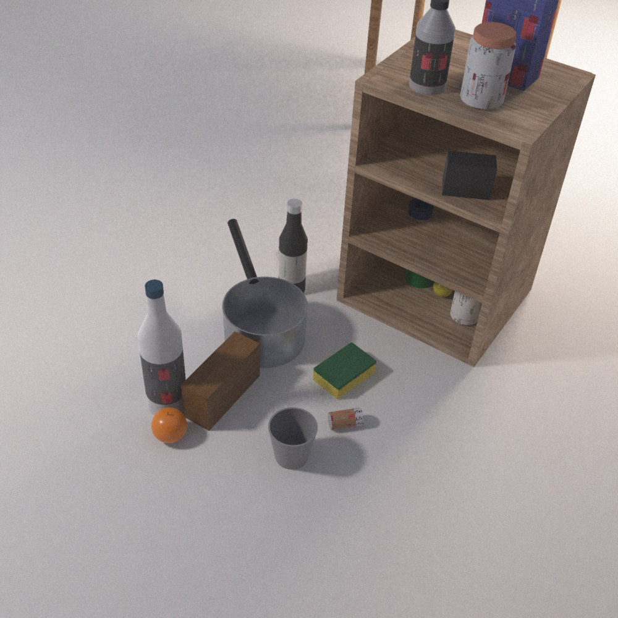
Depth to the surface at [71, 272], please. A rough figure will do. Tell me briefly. I'd estimate 1.9 meters.
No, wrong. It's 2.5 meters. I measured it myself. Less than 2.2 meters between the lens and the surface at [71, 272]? no
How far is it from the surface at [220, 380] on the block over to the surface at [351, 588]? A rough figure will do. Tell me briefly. It comes to 0.6 meters.
